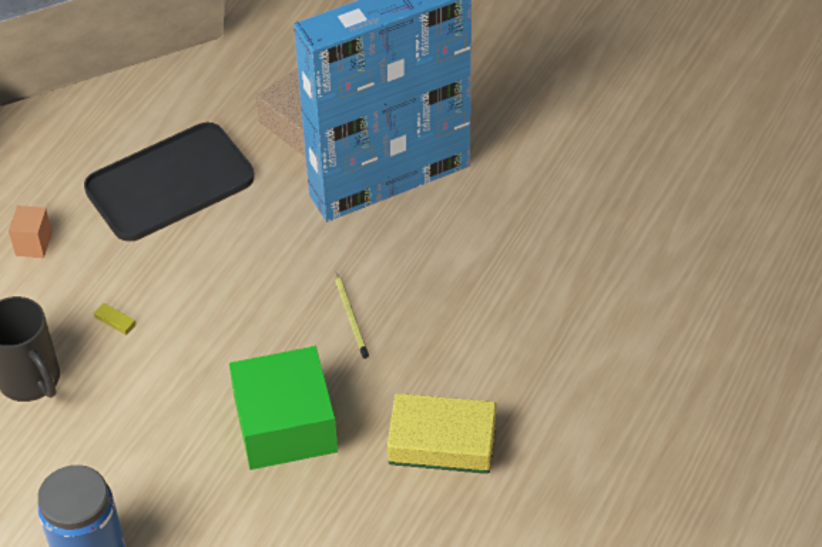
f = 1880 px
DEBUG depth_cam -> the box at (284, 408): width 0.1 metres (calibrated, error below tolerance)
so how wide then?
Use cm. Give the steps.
Actual size = 10.0 cm (from the question)
So the width is 10.0 cm.
